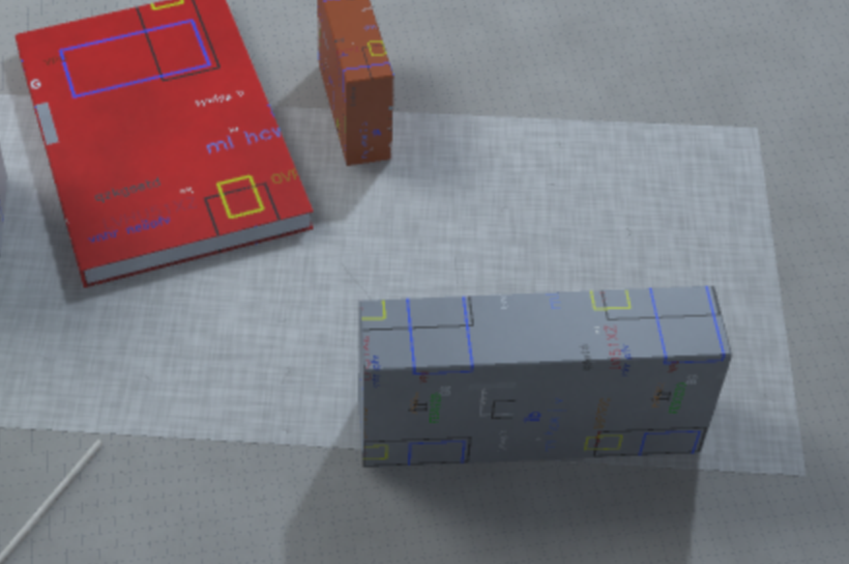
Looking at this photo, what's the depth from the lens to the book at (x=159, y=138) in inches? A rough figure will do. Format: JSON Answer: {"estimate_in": 37}
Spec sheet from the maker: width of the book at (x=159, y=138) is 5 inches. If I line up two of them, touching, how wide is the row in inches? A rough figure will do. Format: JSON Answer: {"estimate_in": 10}
